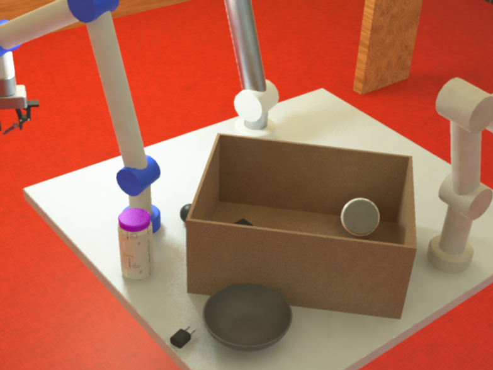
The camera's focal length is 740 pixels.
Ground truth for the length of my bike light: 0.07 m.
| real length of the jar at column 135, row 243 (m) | 0.14 |
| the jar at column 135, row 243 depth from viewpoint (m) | 1.34 |
